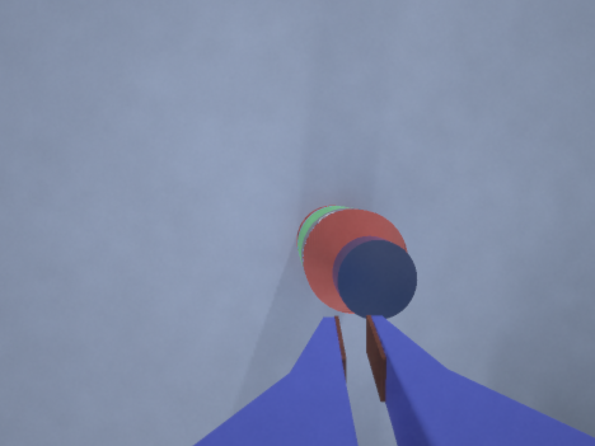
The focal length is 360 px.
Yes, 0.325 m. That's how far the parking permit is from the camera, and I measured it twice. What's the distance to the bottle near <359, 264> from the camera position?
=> The camera is 0.131 m from the bottle near <359, 264>.
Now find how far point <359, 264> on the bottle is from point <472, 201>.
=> That's roughly 0.161 m.
